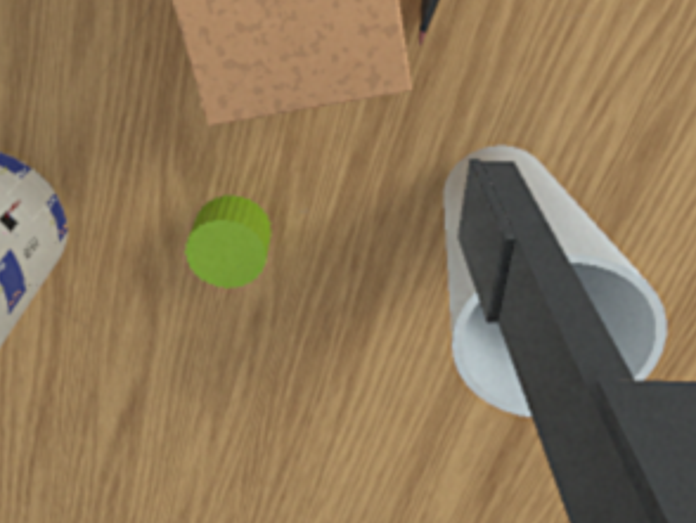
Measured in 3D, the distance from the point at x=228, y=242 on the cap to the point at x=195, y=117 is 2.2 in.
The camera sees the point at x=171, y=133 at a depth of 11.5 in.
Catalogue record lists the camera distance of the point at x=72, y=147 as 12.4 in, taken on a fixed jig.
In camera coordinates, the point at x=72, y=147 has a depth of 12.4 in.
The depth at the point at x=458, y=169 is 12.4 in.
